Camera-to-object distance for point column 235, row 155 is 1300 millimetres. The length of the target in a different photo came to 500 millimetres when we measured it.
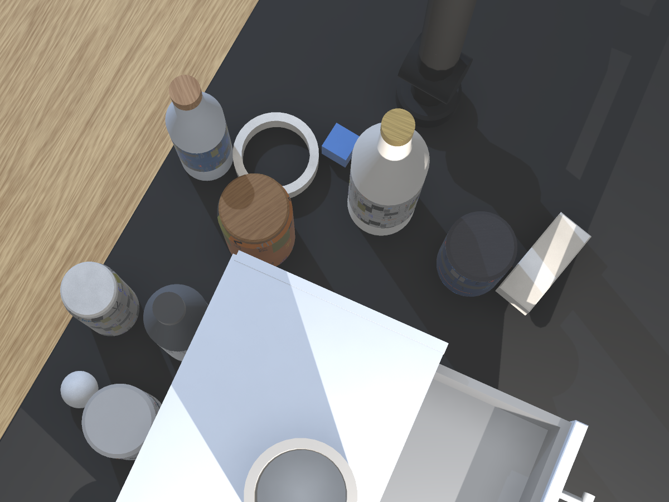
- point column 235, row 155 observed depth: 1300 millimetres.
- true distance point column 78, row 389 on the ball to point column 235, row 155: 297 millimetres.
